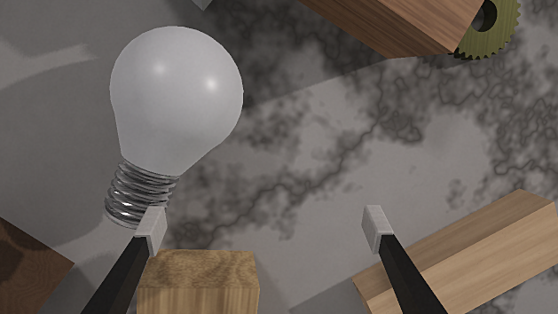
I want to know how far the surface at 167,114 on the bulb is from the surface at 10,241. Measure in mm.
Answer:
~108 millimetres
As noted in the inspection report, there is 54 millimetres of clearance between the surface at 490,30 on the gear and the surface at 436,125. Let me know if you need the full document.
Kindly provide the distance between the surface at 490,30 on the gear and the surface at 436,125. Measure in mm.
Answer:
54 millimetres
